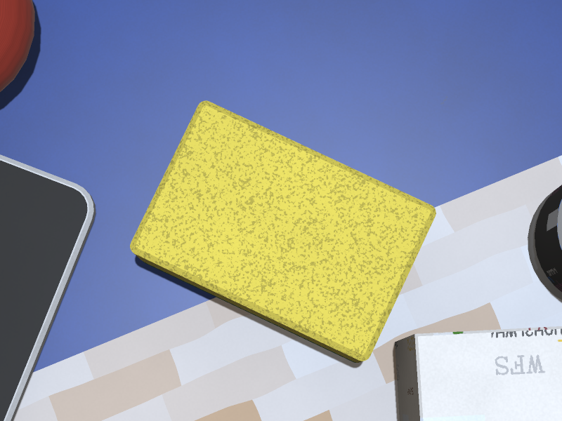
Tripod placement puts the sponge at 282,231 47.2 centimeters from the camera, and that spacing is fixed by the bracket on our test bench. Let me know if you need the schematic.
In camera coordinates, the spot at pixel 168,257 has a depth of 47.1 centimeters.
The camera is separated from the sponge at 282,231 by 47.2 centimeters.
